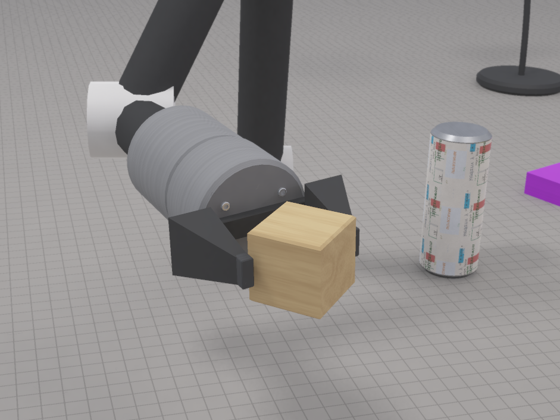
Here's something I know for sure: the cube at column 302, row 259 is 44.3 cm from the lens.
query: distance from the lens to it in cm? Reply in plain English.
It's 44.3 cm away.
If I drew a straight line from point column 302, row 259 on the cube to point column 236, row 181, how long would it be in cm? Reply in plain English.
It comes to 7 cm.
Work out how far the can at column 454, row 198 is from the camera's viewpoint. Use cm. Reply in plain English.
The camera is 82.5 cm from the can at column 454, row 198.
